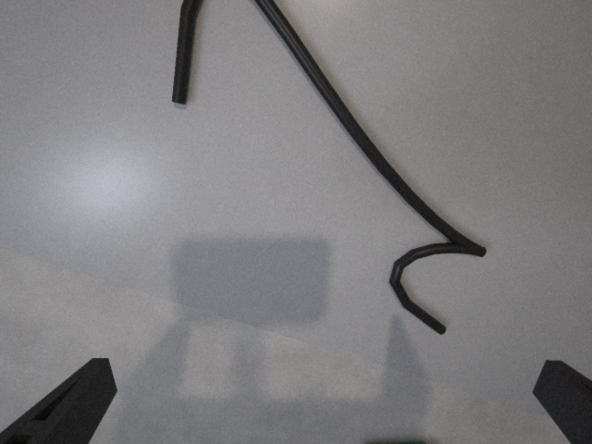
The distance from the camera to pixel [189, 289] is 7.5 inches.
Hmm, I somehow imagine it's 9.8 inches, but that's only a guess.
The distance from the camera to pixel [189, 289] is 7.5 inches.
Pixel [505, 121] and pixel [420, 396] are 7.6 inches apart.
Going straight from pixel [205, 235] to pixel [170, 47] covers 3.8 inches.
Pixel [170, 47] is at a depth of 5.6 inches.
